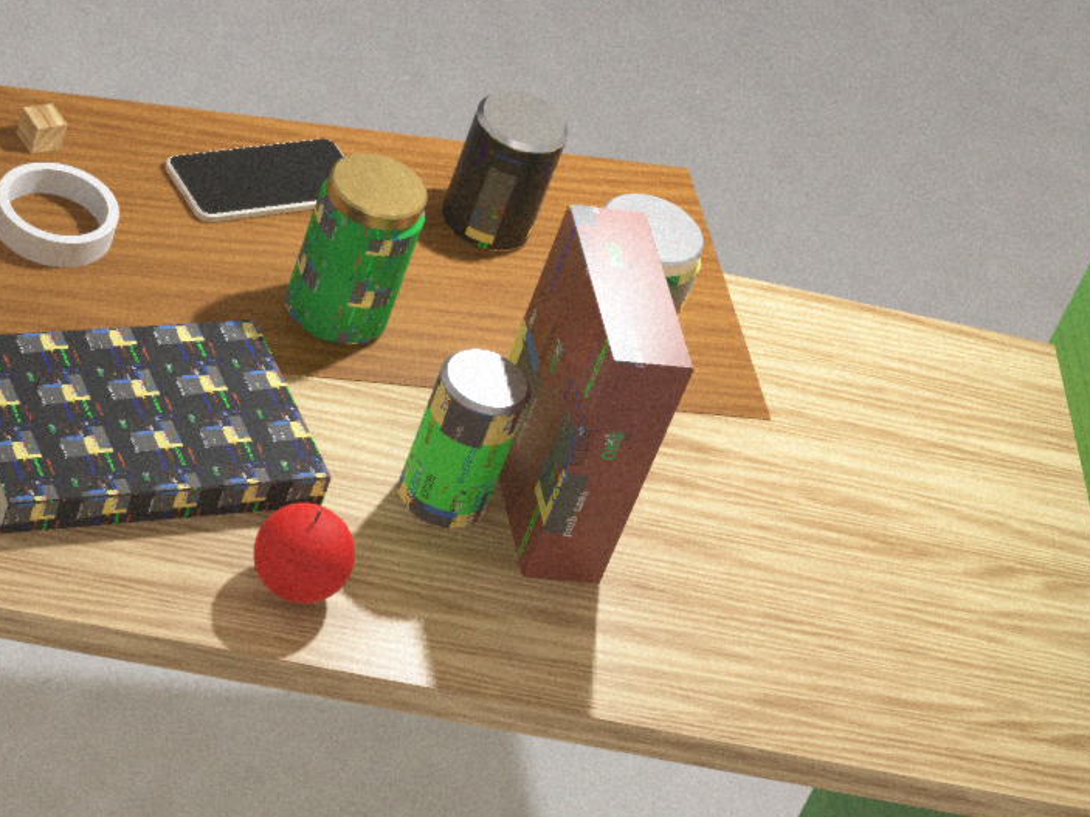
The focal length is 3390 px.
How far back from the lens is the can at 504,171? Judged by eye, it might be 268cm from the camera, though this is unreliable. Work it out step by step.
Real size: about 12.6 cm
Edges: (476, 247), (531, 97)
Size in the image = sqrt((531 - 476)^2 + (247 - 97)^2) = 160 px
Distance = focal length * real size / size in the image = 3390 * 12.6 / 160 = 267.0 cm
